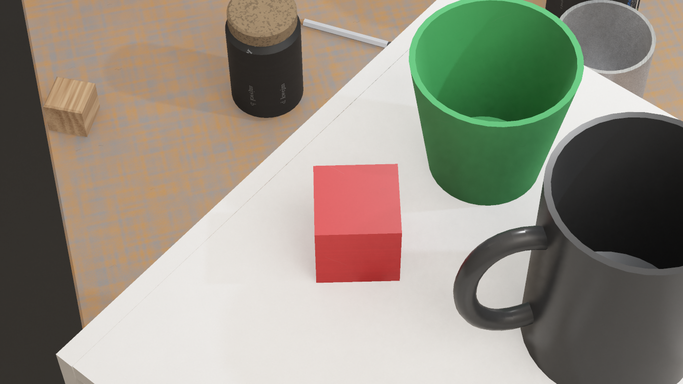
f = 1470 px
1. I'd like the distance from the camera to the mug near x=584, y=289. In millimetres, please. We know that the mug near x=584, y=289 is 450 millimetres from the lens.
The camera is 450 millimetres from the mug near x=584, y=289.
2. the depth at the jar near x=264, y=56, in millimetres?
870 millimetres.
